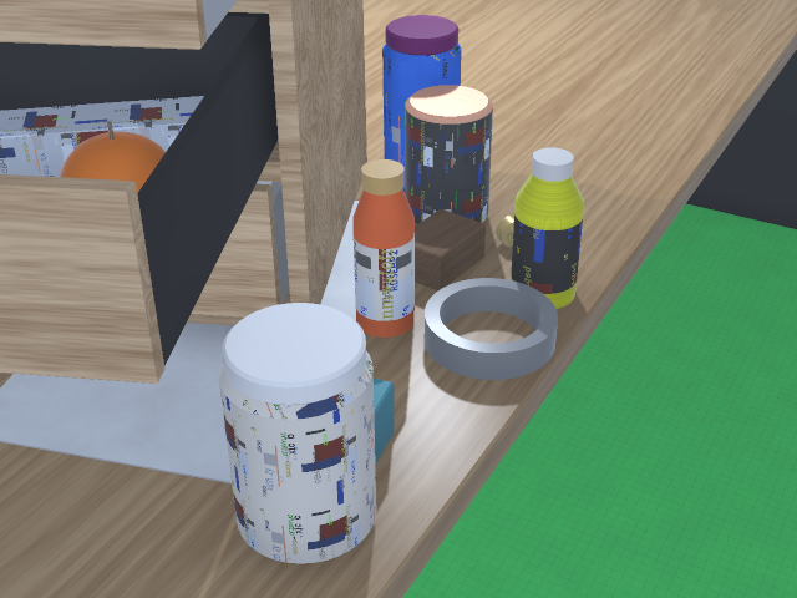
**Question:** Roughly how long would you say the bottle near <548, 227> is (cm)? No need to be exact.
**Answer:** 11 centimetres

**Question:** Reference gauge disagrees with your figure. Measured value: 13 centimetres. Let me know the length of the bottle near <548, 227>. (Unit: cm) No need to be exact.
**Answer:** 13 centimetres

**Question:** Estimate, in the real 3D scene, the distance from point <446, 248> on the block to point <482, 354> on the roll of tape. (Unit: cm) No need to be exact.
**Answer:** 15 centimetres

